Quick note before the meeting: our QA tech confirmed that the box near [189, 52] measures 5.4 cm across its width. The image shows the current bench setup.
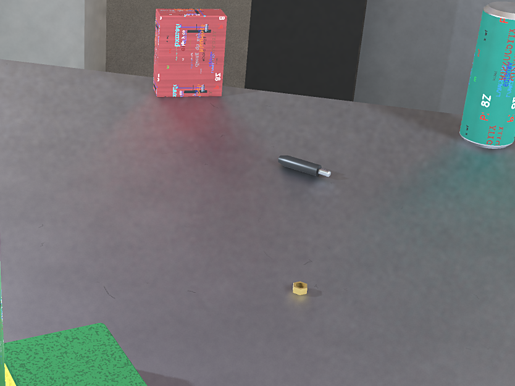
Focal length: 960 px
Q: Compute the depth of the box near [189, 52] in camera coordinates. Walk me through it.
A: Physical size ≈ 5.4 cm (as stated)
Edge pixels: (154, 51), (224, 54)
Size in the image = √((224 - 154)² + (54 - 51)²) = 70 px
Depth = focal length × physical size / size in the image = 960 × 5.4 / 70 = 74.1 cm
